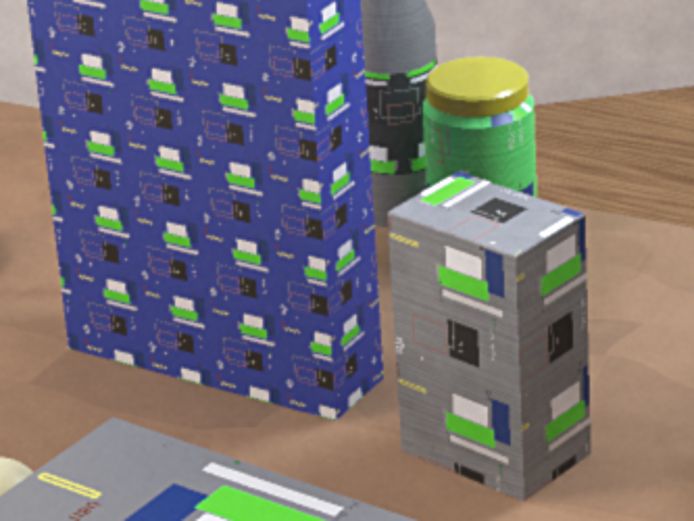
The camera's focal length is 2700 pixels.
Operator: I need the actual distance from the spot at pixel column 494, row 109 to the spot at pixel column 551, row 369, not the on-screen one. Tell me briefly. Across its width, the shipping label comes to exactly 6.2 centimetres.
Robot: Around 26 centimetres, point to point.
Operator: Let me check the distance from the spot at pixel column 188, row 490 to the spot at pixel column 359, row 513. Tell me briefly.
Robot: Looks like 10 centimetres.
